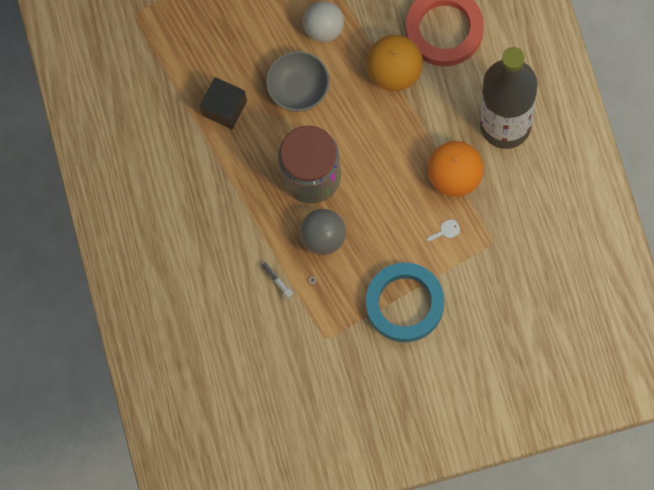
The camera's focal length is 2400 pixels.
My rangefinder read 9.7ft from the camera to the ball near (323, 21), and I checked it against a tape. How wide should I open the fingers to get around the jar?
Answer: 0.2ft
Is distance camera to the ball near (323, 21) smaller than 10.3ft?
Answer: Yes
